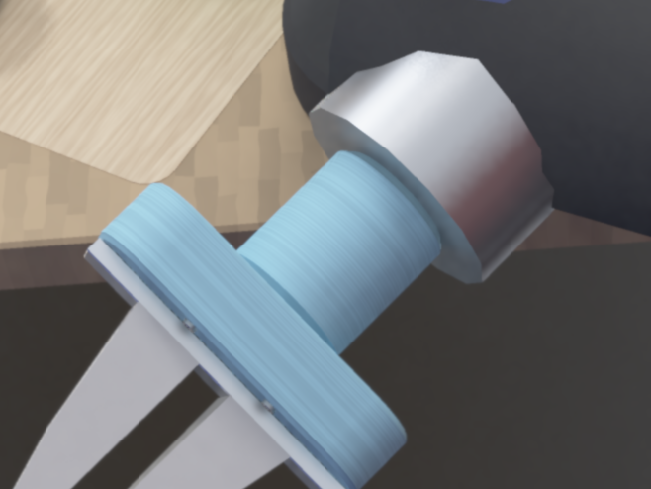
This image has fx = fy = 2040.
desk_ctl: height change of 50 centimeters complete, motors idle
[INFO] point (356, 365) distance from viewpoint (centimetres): 159.9
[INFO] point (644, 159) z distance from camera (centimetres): 60.5
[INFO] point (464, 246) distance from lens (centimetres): 62.6
